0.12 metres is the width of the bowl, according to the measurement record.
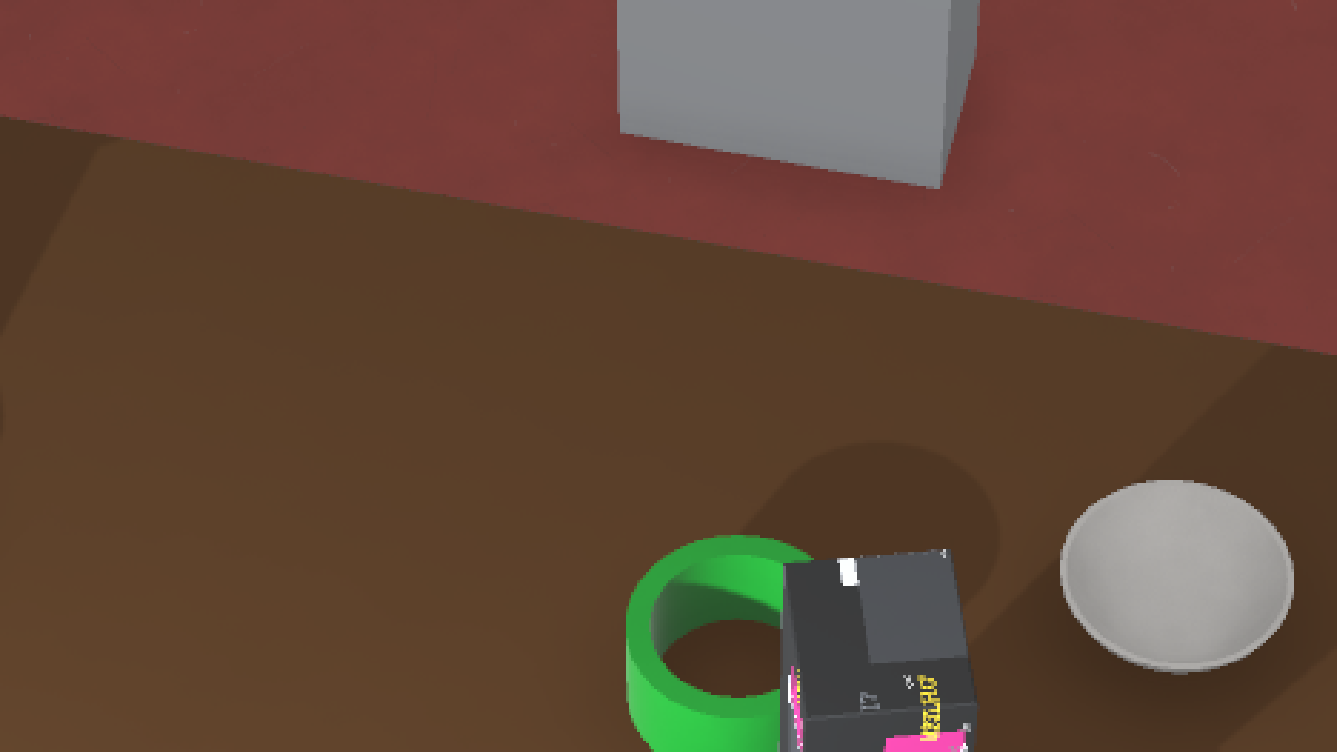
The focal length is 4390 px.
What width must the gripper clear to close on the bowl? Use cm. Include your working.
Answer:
Actual size ~ 12.0 cm (from the question)
Answer: 12.0 cm
